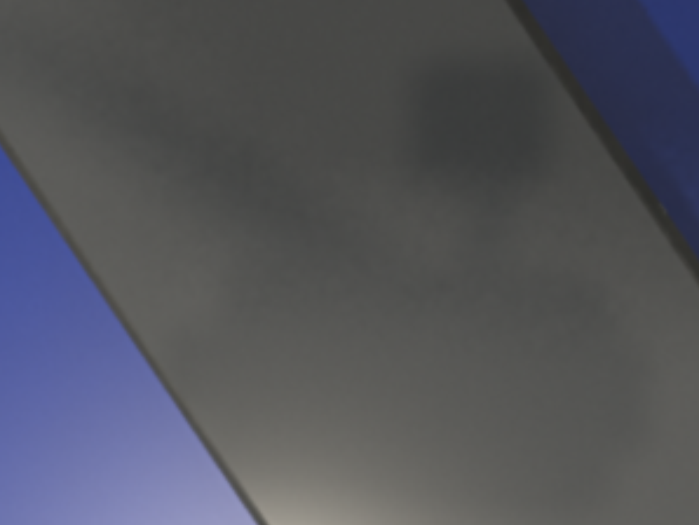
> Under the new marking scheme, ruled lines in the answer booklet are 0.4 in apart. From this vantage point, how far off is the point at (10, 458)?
7.3 in
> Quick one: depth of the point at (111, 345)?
7.1 in
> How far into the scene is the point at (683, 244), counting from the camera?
6.5 in
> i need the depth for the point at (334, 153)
6.6 in
